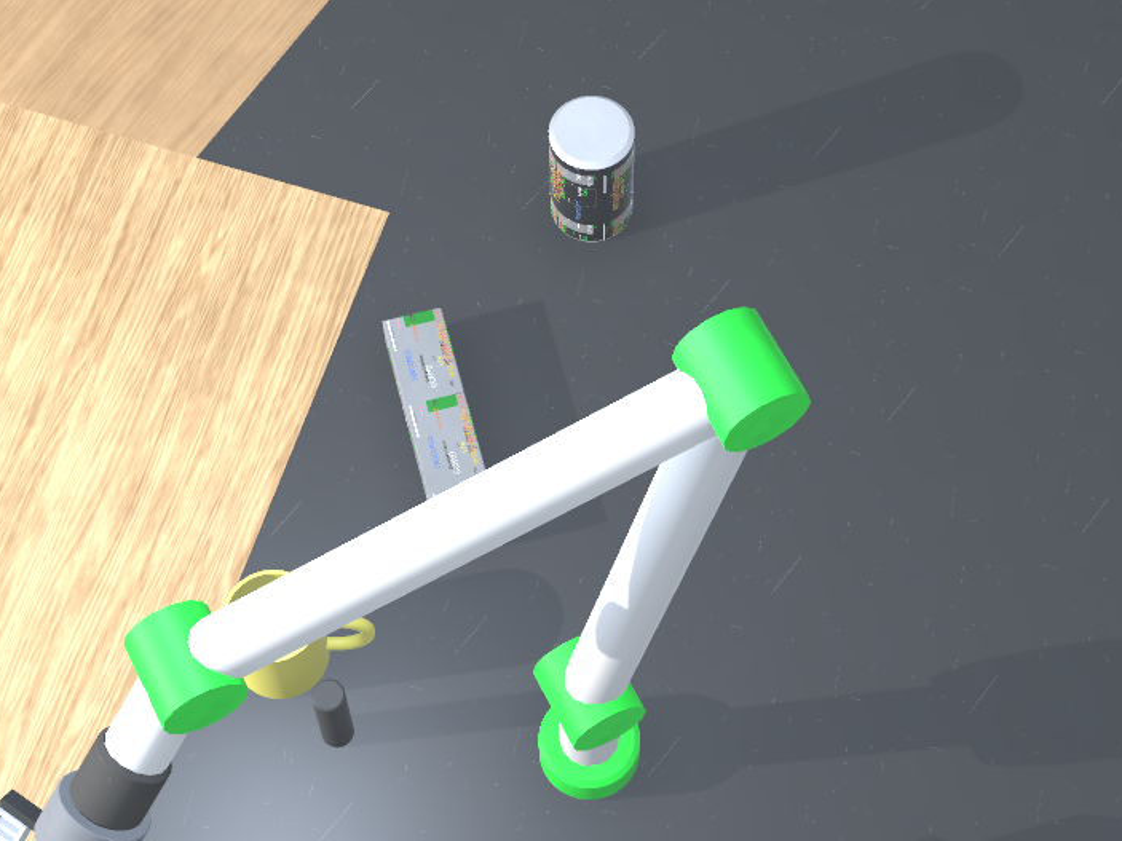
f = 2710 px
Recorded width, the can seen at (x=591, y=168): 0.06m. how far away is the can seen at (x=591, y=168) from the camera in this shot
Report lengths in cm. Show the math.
Physical span = 6.0 cm (your figure)
Edge pixels: (549, 169), (632, 169)
Span in the image = 632 - 549 = 83 px
Distance from the camera = focal length * physical span / span in the image = 2710 * 6.0 / 83 = 195.9 cm
